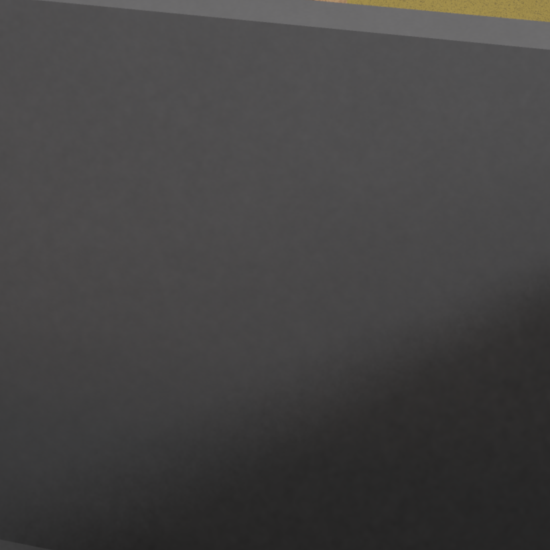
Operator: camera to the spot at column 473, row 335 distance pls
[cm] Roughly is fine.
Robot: 25
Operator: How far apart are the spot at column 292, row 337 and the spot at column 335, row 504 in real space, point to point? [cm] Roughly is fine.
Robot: 7
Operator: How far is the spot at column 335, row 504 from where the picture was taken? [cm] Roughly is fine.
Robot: 32
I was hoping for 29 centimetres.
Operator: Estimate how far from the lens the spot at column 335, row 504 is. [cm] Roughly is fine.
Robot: 32
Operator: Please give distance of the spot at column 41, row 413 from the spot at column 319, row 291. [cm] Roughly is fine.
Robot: 11
